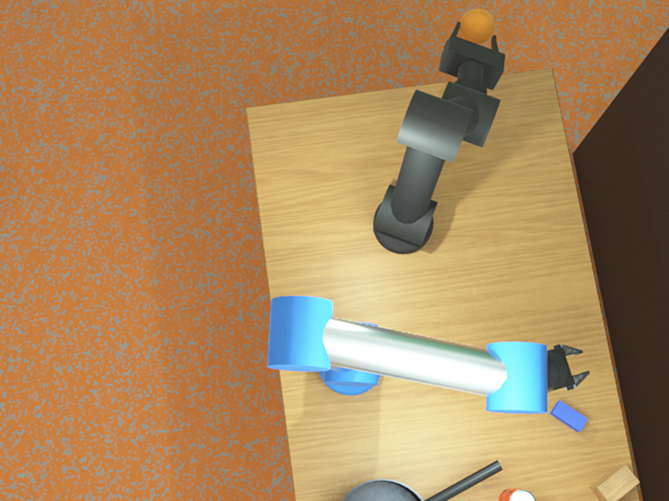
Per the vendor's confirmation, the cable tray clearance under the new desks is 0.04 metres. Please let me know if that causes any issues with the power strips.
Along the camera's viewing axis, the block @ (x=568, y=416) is 2.03 metres out.
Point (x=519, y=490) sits 1.89 metres from the camera.
